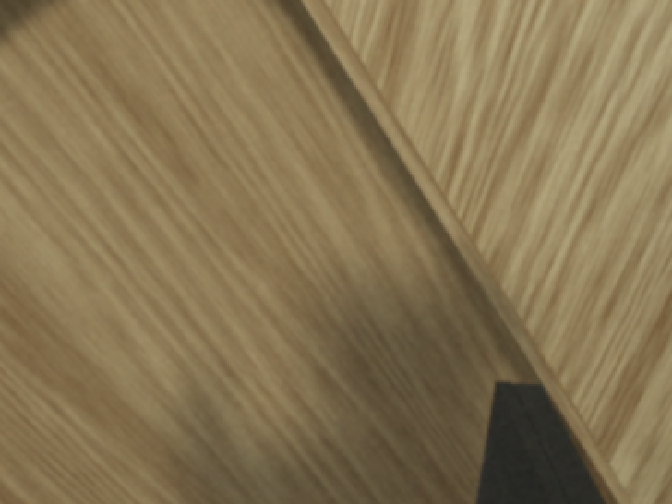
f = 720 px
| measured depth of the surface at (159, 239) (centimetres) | 23.9 |
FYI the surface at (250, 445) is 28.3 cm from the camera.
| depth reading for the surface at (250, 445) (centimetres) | 28.3 |
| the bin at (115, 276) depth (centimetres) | 24.4 |
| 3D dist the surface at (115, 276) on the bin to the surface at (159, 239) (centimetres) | 2.1 |
